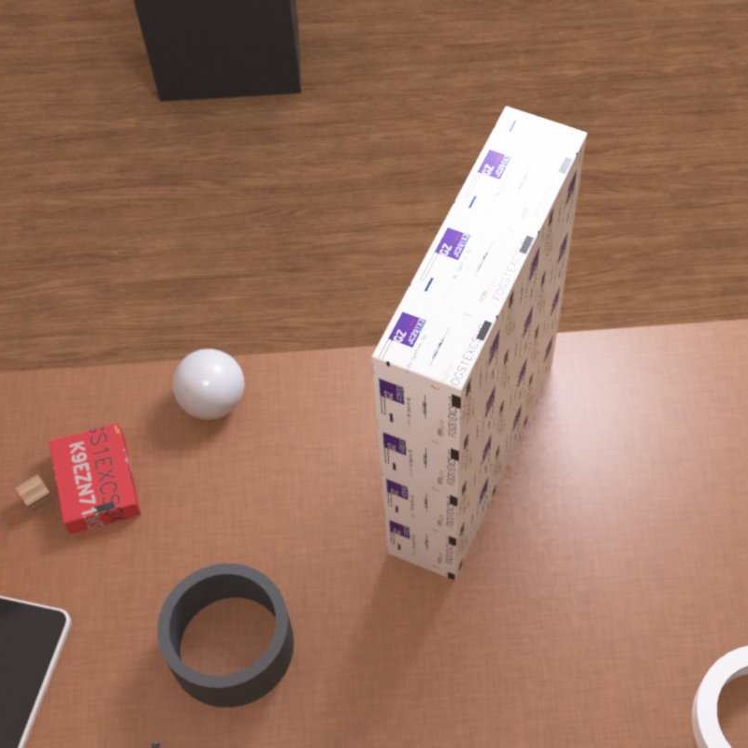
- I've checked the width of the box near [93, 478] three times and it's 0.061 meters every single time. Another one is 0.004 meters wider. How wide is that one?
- That comes to 0.065 meters.
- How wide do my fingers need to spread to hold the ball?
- 0.058 meters wide.
